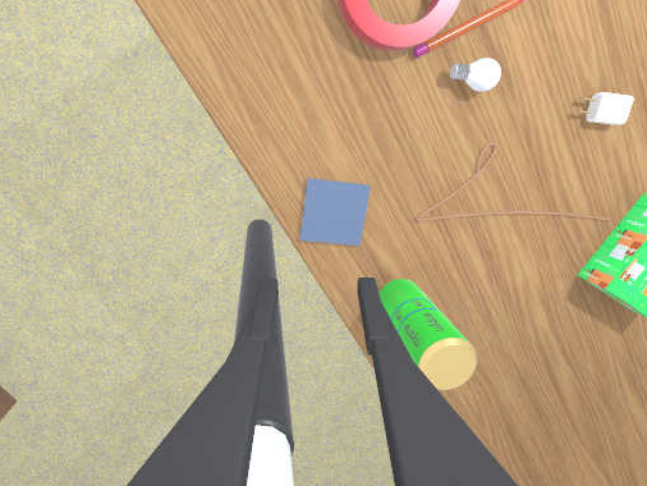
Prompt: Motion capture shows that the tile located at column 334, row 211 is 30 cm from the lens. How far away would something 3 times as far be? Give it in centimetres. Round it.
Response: 90 cm

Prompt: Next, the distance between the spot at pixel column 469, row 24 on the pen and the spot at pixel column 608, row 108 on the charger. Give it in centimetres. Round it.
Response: 13 cm

